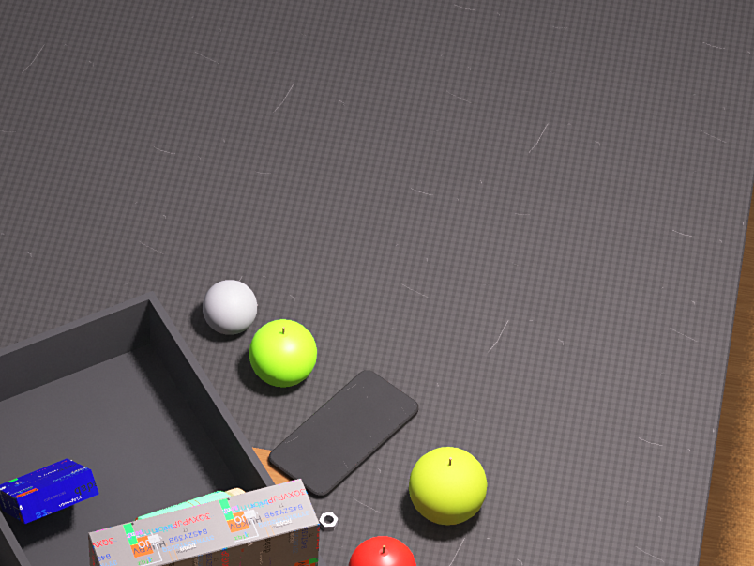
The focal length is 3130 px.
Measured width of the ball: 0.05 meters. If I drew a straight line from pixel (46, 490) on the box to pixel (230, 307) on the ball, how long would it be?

~0.28 meters

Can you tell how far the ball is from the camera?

~2.92 meters

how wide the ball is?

0.05 meters

